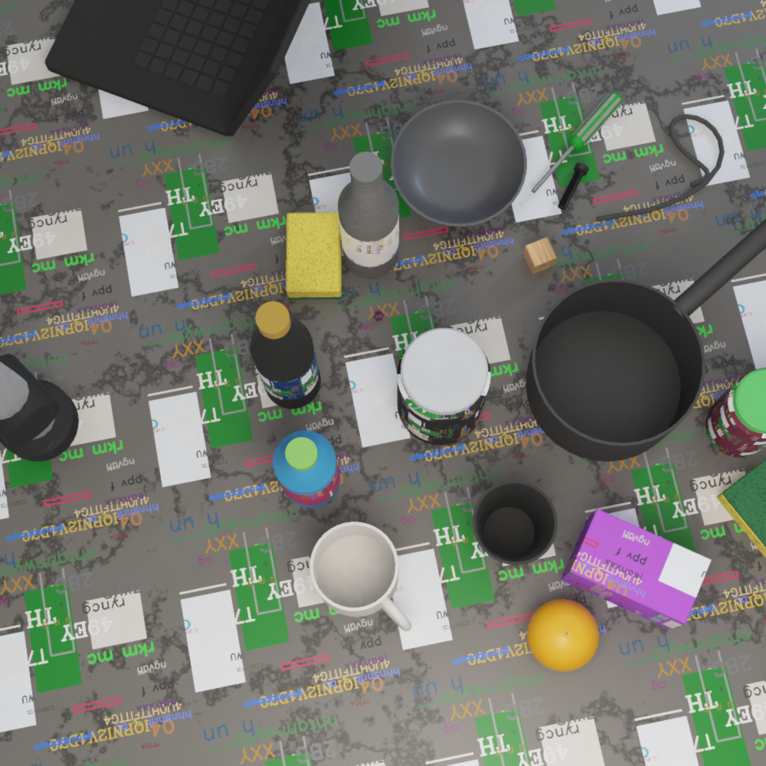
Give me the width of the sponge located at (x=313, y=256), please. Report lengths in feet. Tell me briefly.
My estimate is 0.2 ft.

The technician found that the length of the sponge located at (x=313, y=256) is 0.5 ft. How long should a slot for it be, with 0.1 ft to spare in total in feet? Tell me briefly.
That comes to 0.6 ft.

